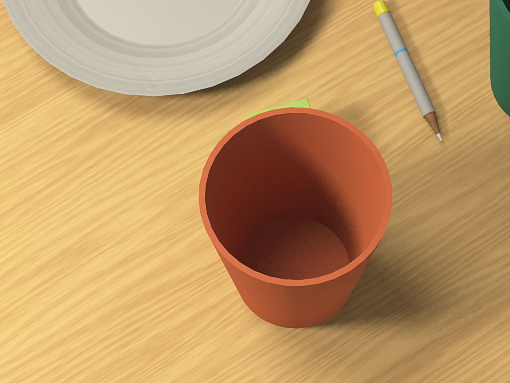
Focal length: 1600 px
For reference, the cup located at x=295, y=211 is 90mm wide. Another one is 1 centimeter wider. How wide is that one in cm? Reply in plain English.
That would be 10 centimeters.

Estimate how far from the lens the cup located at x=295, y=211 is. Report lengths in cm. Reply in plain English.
The camera is 84.9 centimeters from the cup located at x=295, y=211.

